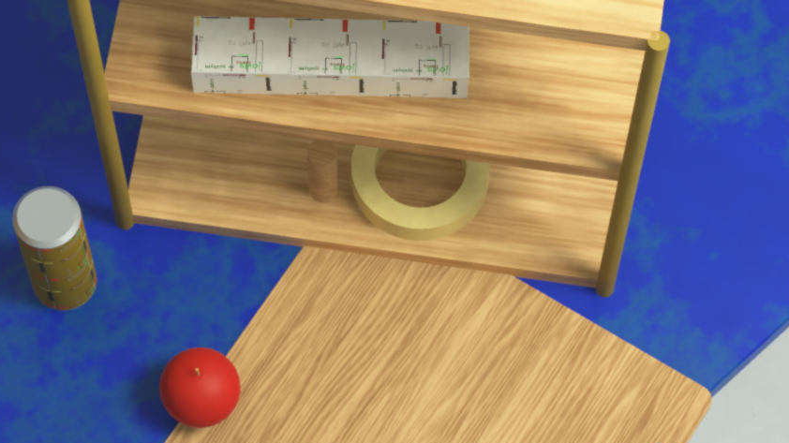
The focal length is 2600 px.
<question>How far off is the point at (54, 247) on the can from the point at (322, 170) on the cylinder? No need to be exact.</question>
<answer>0.2m</answer>
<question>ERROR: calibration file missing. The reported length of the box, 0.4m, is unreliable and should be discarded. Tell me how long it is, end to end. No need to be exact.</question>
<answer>0.2m</answer>
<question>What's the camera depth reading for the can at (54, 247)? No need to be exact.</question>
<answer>2m</answer>
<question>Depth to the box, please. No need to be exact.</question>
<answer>1.9m</answer>
